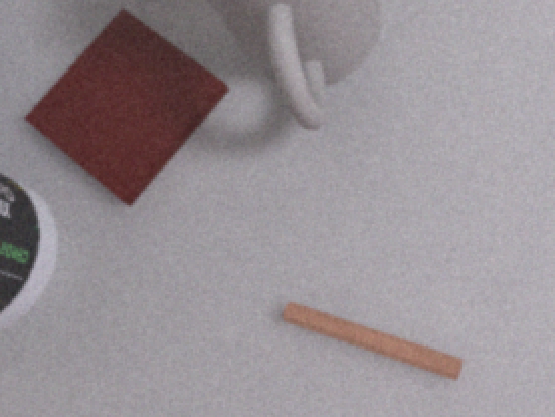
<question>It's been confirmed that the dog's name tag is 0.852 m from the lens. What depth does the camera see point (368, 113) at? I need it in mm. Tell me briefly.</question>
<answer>376 millimetres, roughly.</answer>
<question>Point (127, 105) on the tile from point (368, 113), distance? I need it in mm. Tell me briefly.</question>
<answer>I'd say 110 millimetres.</answer>
